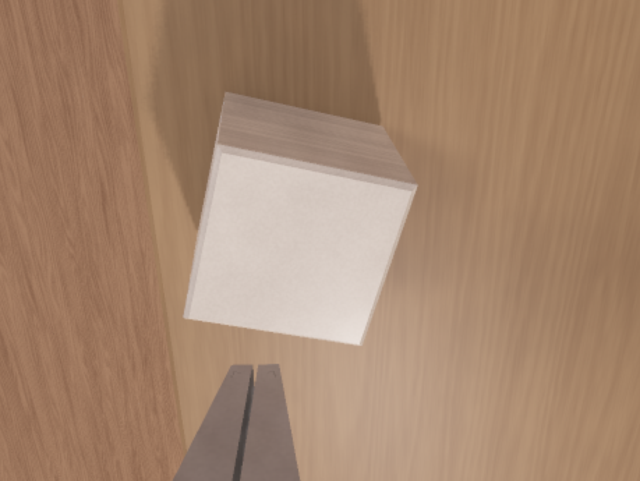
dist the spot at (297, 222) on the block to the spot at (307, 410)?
That's roughly 122 millimeters.
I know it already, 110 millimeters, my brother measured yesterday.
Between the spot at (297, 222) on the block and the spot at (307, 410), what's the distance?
The stated value is 110 millimeters.
